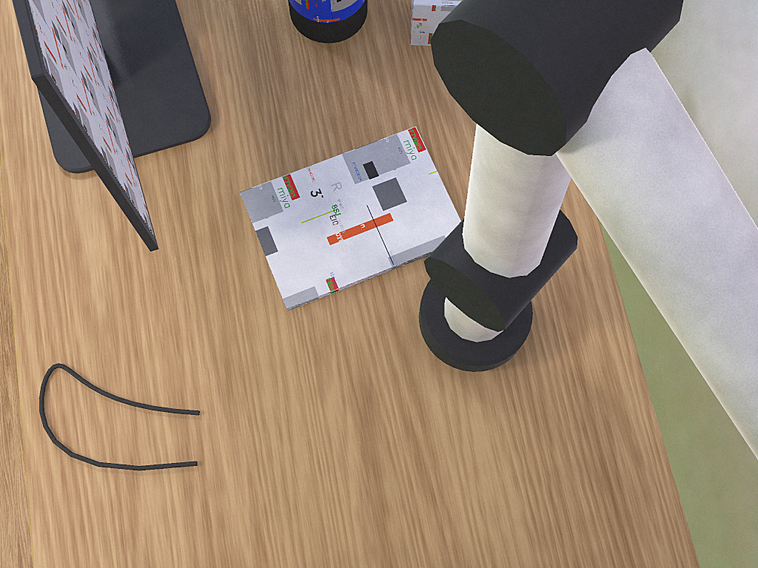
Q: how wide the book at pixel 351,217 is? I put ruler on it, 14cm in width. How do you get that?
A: True size ≈ 14.0 cm (from the question)
No estimate is needed, so the answer is 14.0 cm.
